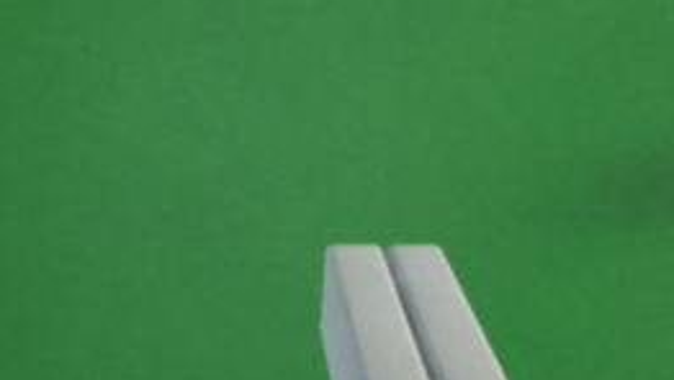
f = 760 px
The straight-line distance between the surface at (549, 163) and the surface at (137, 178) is 6.2 inches.
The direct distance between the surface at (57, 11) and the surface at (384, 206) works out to 5.7 inches.
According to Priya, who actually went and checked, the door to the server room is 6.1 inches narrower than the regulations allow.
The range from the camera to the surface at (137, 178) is 12.2 inches.
